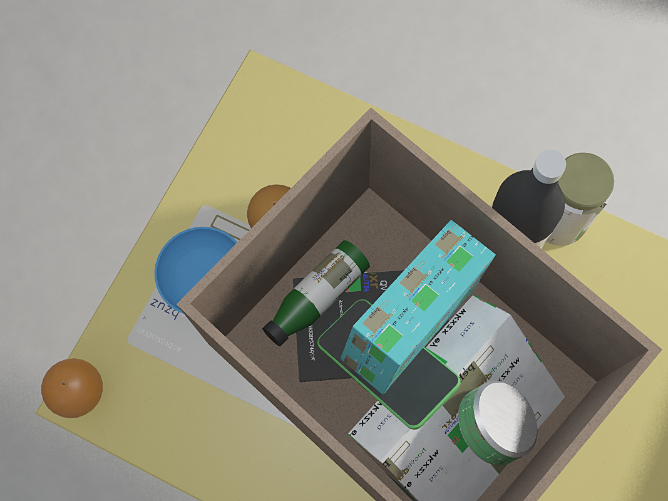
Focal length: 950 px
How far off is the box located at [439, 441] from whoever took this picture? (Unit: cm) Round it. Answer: 102 centimeters
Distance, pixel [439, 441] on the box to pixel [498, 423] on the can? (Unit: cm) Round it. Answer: 8 centimeters
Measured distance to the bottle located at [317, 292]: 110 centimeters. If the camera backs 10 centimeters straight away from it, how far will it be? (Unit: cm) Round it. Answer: 120 centimeters
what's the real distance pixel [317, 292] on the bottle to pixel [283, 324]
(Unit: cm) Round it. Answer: 5 centimeters
